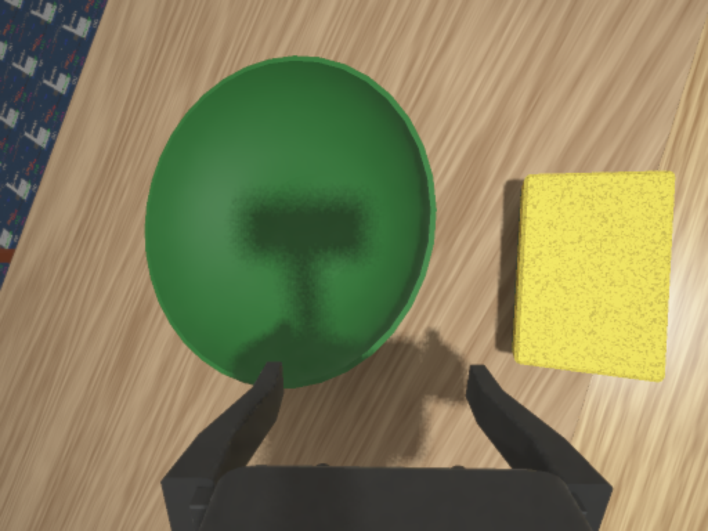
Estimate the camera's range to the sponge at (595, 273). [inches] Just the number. 7
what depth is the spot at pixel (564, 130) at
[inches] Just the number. 9
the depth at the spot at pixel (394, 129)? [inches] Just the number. 8
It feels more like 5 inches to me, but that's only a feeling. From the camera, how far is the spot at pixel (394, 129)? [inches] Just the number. 8
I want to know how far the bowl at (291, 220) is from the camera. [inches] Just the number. 11
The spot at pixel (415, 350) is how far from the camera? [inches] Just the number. 10
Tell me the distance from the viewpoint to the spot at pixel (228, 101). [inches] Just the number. 10
